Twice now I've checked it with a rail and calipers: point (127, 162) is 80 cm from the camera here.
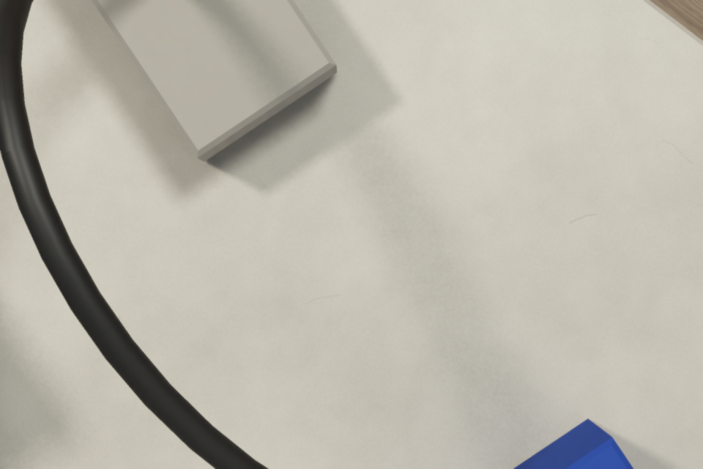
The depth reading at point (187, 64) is 76 cm.
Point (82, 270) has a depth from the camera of 59 cm.
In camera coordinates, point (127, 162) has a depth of 80 cm.
